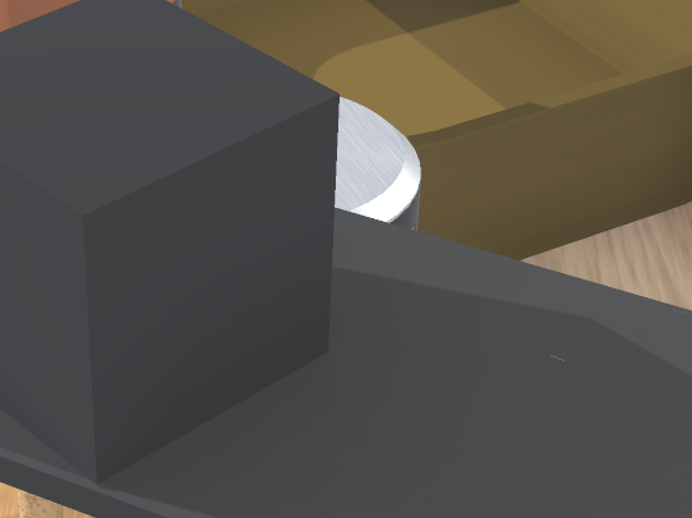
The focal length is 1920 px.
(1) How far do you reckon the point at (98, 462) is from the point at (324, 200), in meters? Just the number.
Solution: 0.057
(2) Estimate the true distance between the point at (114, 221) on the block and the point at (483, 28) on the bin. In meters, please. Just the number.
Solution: 0.476
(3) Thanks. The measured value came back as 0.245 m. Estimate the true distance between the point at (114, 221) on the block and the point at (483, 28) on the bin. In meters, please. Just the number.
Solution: 0.245
